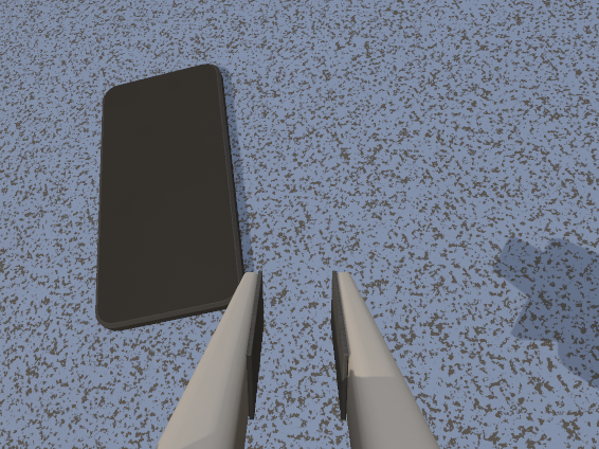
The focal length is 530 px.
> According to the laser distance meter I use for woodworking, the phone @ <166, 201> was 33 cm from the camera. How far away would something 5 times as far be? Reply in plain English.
That would be 165 cm.
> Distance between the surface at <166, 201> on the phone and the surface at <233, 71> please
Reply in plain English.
The surface at <166, 201> on the phone and the surface at <233, 71> are 11.6 cm apart.
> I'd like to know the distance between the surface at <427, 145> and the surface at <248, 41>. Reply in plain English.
Going straight from the surface at <427, 145> to the surface at <248, 41> covers 16.1 cm.
